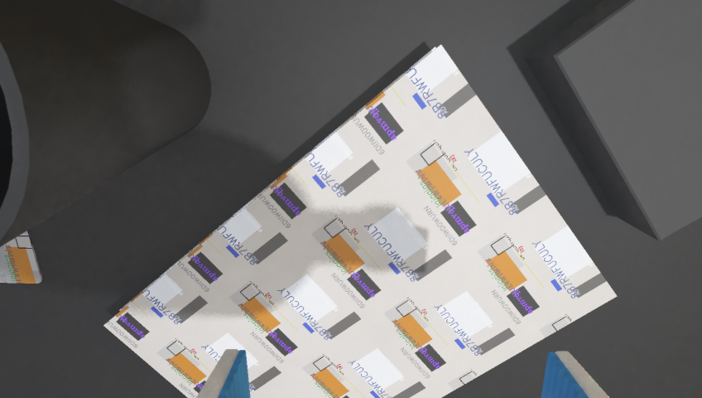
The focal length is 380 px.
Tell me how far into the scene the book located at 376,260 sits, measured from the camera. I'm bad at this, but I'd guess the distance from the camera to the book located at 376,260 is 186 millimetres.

around 181 millimetres

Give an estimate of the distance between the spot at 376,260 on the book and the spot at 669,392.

around 191 millimetres

